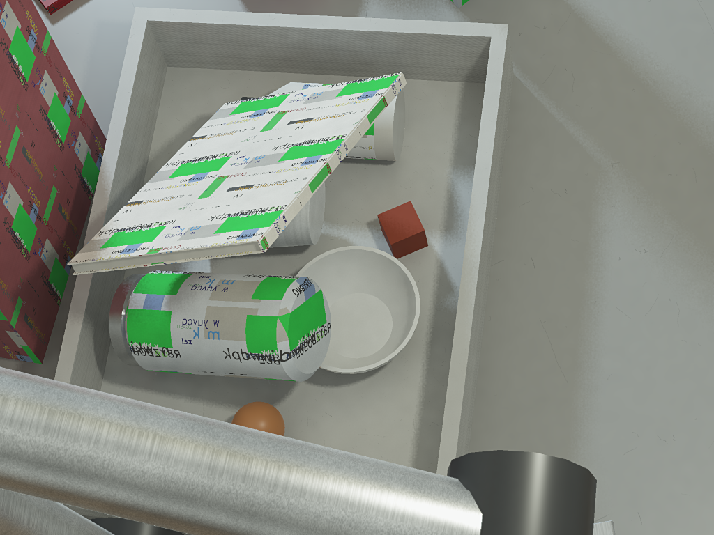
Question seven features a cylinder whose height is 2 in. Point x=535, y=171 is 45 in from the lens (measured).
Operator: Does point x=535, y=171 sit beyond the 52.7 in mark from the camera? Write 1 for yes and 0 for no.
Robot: 0
